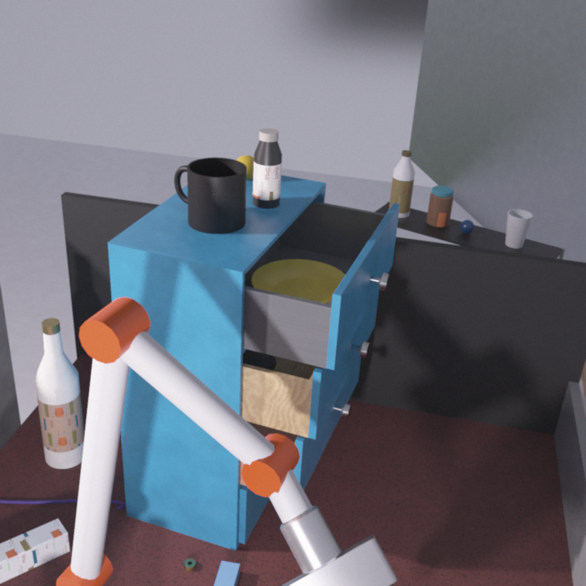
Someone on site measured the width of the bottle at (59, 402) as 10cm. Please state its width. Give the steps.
Actual span ≈ 10.0 cm (given)
Answer: 10.0 cm
